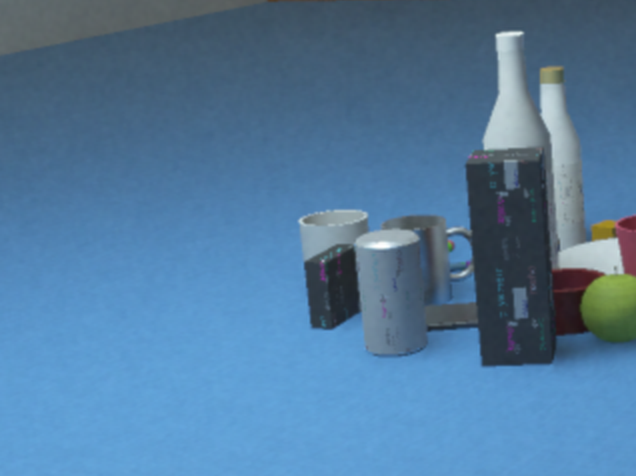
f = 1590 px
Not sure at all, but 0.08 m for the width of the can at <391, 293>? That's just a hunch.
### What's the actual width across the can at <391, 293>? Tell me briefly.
About 0.06 m.

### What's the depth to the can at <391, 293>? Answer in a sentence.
I'd say 1.62 m.

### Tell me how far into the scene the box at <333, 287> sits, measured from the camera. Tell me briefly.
1.75 m or so.

